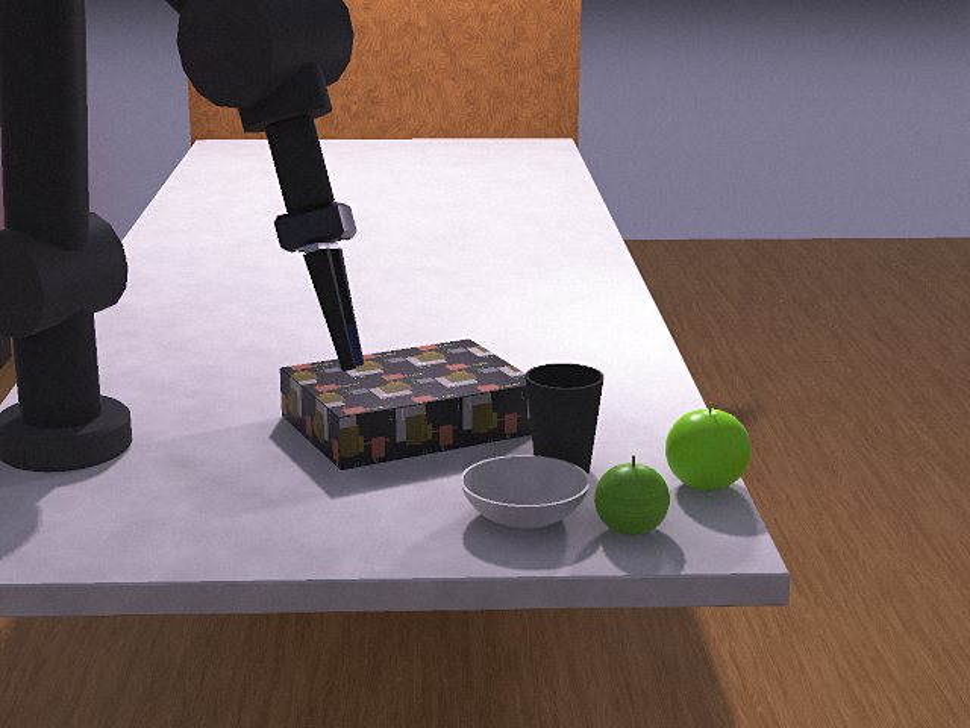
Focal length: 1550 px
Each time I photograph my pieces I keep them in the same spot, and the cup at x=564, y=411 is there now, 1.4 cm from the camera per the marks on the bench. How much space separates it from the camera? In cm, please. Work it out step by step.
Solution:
1.4 cm can't be right, so I'll go by the picture.
Real size ~ 6.3 cm
Endpoints: (529, 410), (596, 420)
Size in the image = sqrt((596 - 529)**2 + (420 - 410)**2) = 68 px
Depth = focal length * real size / size in the image = 1550 * 6.3 / 68 = 143.6 cm
